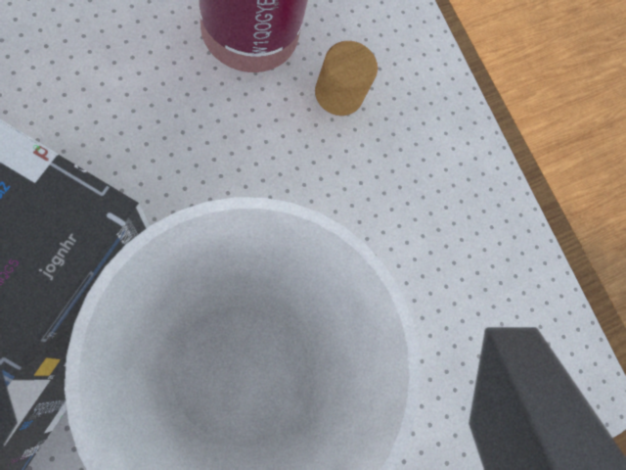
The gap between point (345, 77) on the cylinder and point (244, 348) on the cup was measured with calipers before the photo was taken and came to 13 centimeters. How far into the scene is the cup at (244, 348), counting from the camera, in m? 0.252m.
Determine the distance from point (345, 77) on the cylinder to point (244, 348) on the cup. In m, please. 0.13m.
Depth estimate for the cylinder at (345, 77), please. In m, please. 0.264m.
